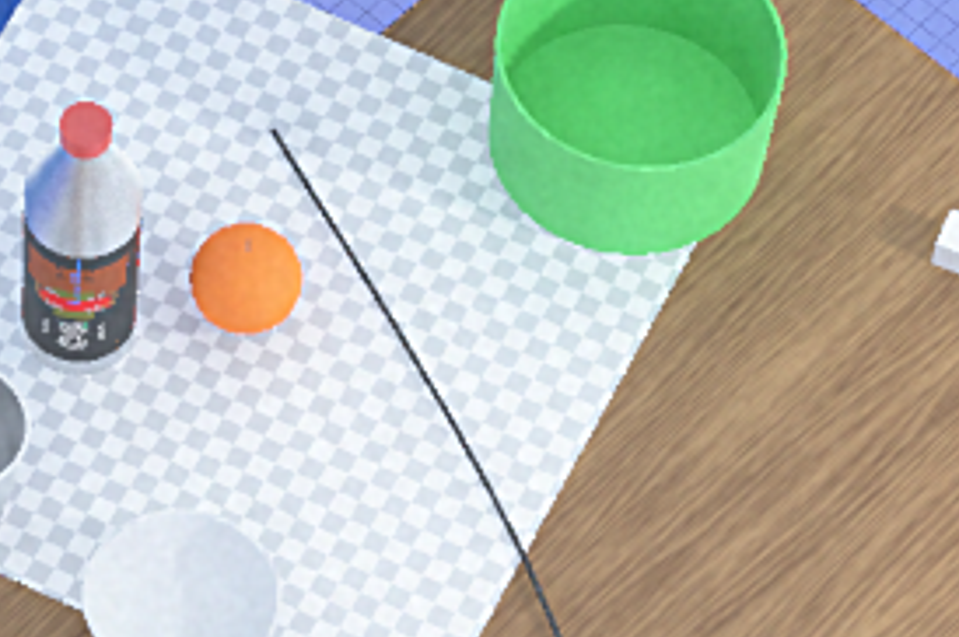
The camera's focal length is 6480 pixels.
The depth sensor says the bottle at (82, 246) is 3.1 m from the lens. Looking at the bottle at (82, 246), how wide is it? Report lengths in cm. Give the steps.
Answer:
Distance ~ 310.0 cm, as given
Opposite edges: (26, 235), (138, 240)
Apparent size = sqrt((138 - 26)**2 + (240 - 235)**2) = 112 px
Real size = distance * apparent size / focal length = 310.0 * 112 / 6480 = 5.4 cm
